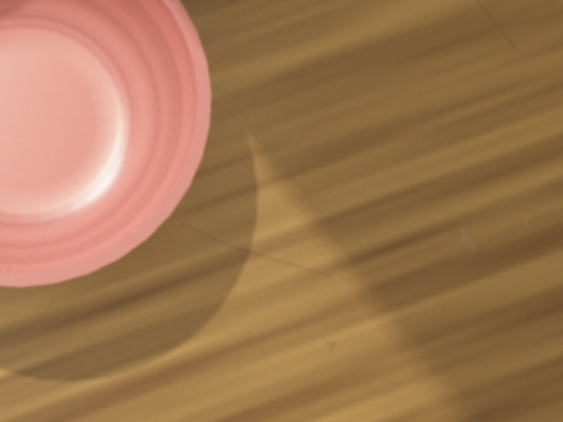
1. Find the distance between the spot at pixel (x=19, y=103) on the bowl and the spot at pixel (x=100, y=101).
about 1.9 cm
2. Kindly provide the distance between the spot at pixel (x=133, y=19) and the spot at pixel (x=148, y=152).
about 3.2 cm
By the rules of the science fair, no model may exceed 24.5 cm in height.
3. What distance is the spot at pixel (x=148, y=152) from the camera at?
about 33.3 cm
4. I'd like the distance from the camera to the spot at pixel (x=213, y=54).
about 34.9 cm
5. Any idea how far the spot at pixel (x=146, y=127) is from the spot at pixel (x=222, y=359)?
about 5.6 cm
